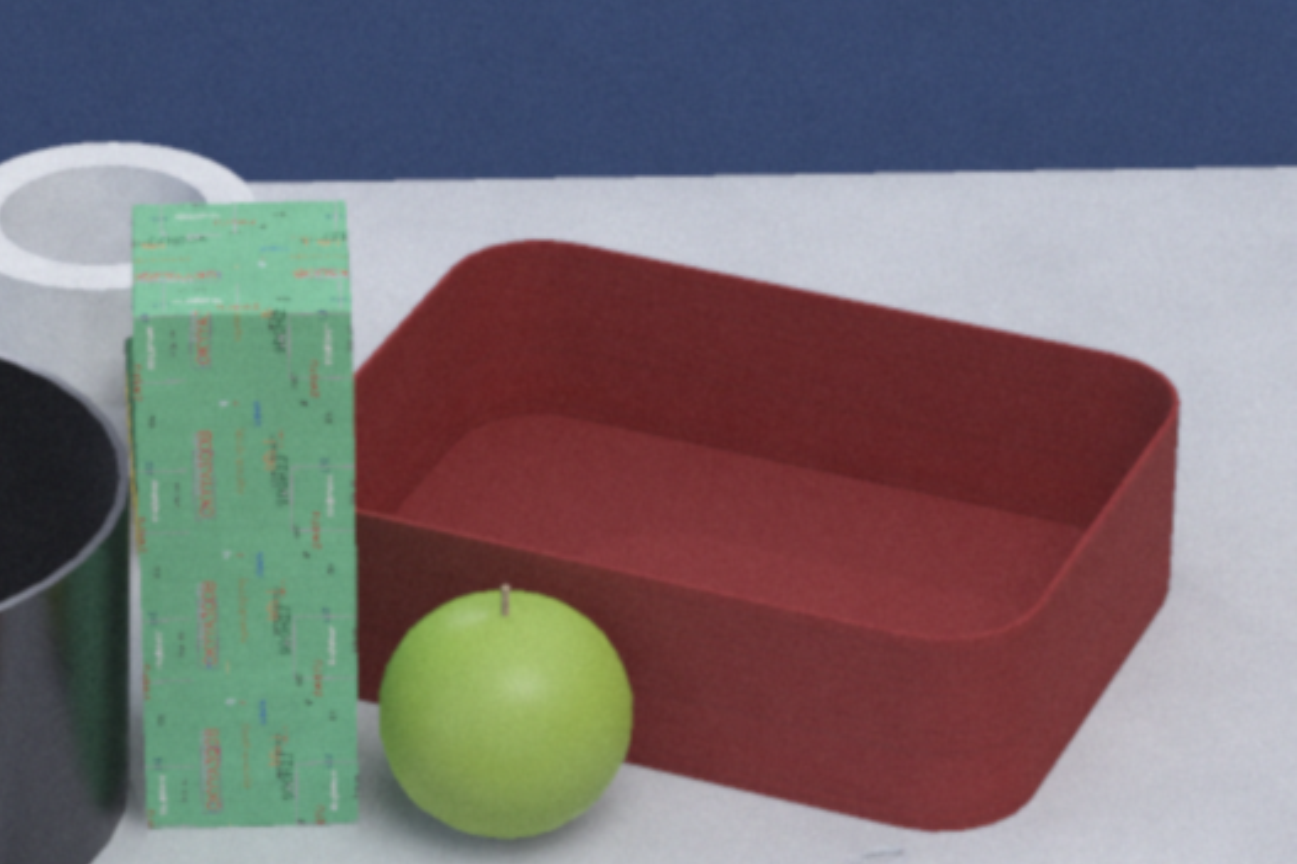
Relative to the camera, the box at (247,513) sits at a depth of 217 cm.
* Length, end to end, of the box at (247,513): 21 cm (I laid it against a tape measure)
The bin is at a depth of 250 cm.
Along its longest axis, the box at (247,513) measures 21 cm.
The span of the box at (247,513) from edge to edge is 7 cm.
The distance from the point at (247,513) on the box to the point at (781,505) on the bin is 30 cm.
